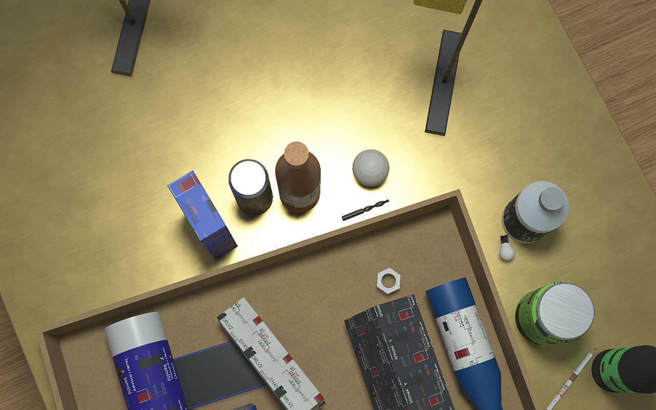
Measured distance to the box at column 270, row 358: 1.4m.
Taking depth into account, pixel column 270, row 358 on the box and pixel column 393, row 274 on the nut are 0.241m apart.
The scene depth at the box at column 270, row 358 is 1.4m.
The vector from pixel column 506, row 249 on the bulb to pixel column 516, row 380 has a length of 0.208m.
